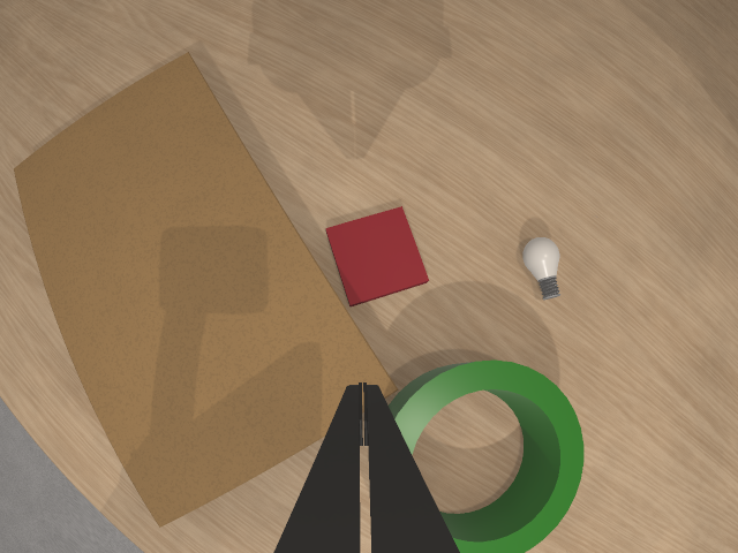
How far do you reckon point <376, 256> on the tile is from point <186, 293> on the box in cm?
10.7 centimetres
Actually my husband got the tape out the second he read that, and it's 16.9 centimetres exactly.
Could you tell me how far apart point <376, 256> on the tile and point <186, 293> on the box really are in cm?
16.9 centimetres
